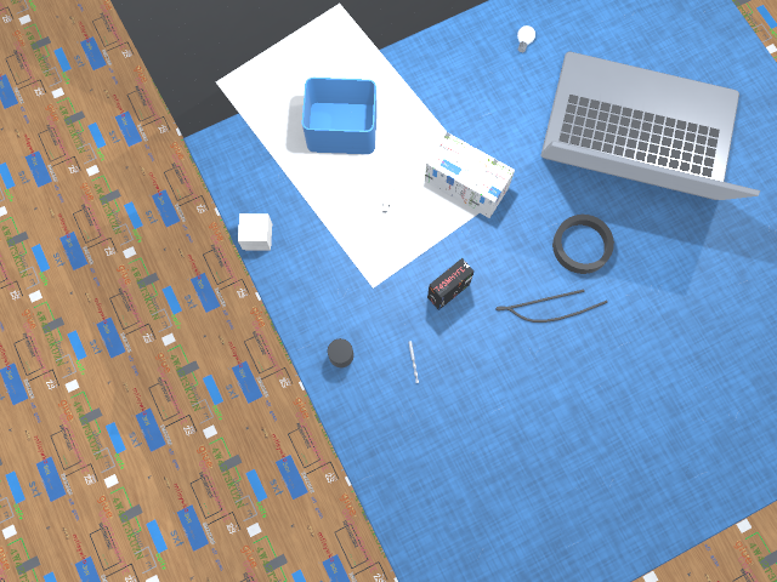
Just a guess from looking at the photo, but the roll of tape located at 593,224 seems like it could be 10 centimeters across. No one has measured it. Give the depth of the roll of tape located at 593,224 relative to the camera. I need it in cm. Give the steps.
Real size ≈ 9.5 cm
Opposite edges: (558, 227), (607, 260)
Apparent size = √((607 − 558)² + (260 − 227)²) = 59 px
Focal length ≈ 840 px
Distance from the camera = focal length × real size ÷ apparent size = 840 × 9.5 ÷ 59 = 135.3 cm
